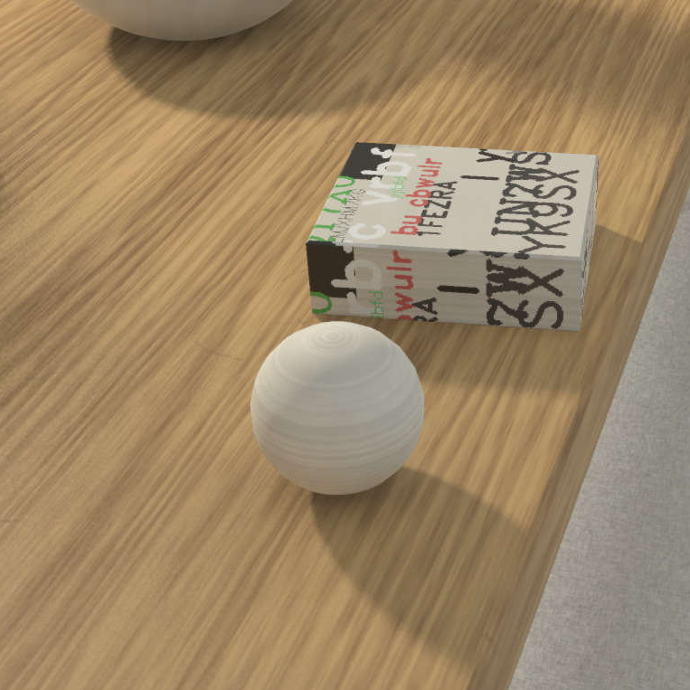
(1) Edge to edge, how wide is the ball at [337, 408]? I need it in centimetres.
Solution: Around 4.1 cm, I'd say.
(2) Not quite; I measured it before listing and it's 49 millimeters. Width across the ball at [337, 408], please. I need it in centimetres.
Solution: According to the information above, 4.9 cm.
